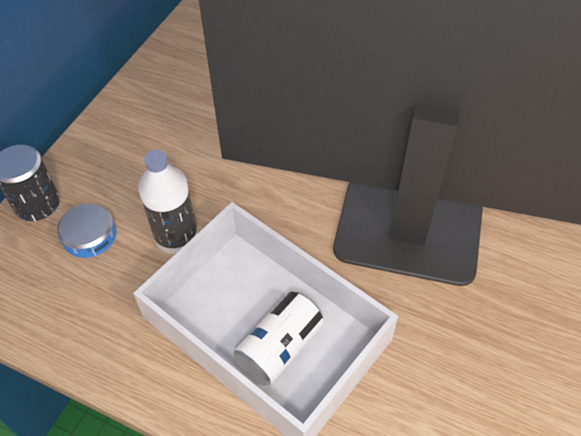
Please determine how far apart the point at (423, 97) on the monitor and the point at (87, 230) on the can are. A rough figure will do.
approximately 54cm
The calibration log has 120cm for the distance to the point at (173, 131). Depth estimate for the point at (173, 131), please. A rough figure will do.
120cm
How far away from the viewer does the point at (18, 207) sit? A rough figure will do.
approximately 106cm
